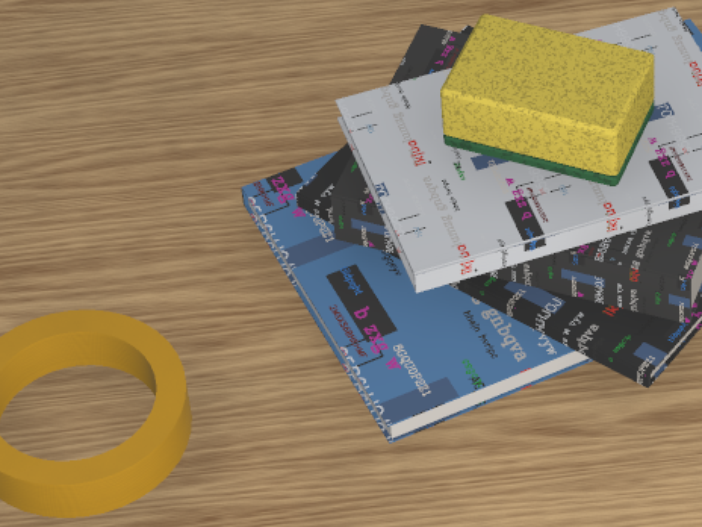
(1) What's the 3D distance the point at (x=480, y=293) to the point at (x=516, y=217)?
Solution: Around 0.05 metres.
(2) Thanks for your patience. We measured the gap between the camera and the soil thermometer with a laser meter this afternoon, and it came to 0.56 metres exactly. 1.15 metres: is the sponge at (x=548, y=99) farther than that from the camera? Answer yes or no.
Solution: Yes
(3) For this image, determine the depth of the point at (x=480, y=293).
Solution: Approximately 1.5 metres.
